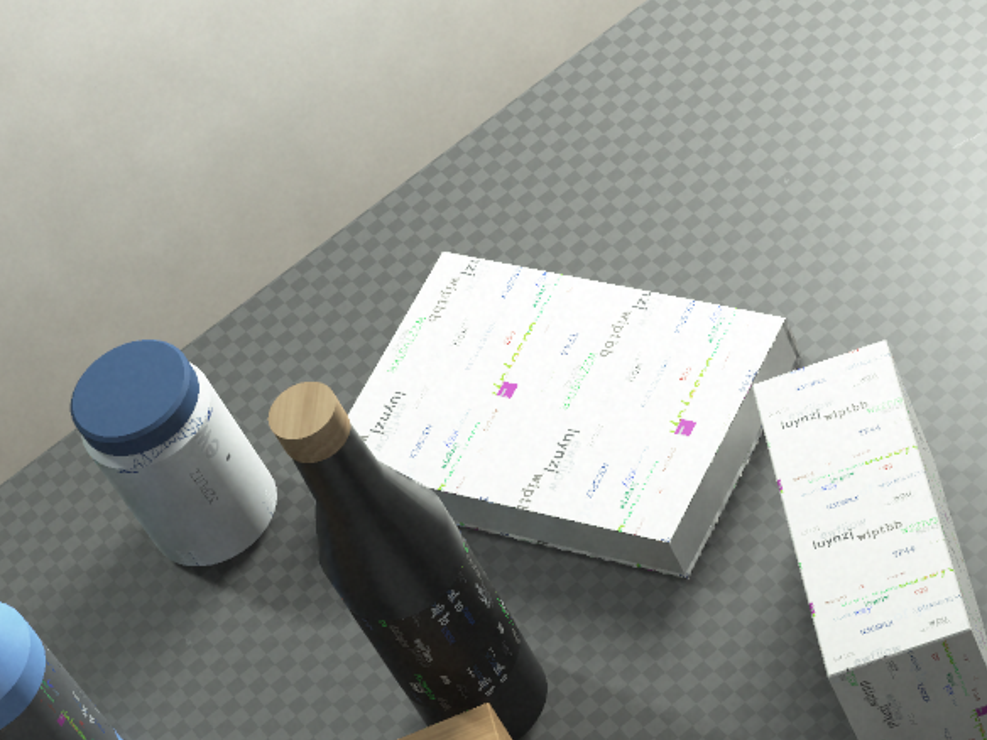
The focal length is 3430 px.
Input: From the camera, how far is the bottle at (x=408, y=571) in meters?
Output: 1.49
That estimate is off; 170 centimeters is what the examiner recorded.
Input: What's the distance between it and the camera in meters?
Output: 1.7
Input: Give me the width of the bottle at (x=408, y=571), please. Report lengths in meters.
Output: 0.07
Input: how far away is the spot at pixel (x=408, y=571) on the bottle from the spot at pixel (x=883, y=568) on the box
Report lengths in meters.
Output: 0.24
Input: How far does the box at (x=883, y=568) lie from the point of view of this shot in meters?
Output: 1.69
